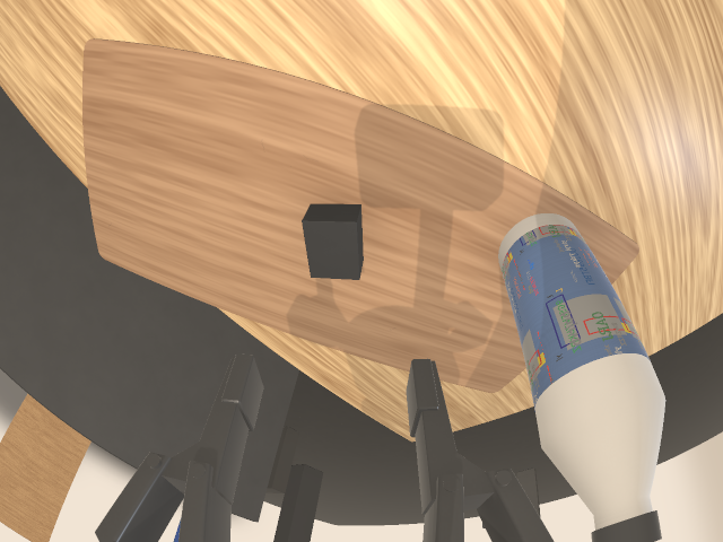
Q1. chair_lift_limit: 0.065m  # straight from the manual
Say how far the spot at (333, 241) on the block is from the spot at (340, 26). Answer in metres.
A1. Straight line: 0.13m.

